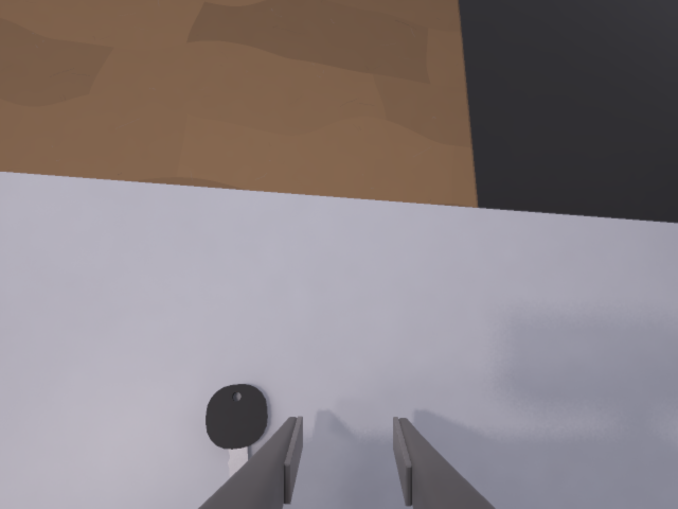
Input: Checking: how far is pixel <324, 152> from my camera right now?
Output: roughly 238 mm
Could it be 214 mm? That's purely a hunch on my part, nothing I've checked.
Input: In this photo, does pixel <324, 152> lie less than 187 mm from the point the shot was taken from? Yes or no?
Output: no
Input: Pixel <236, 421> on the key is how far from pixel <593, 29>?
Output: roughly 1765 mm
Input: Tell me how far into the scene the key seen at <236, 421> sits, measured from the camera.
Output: roughly 177 mm
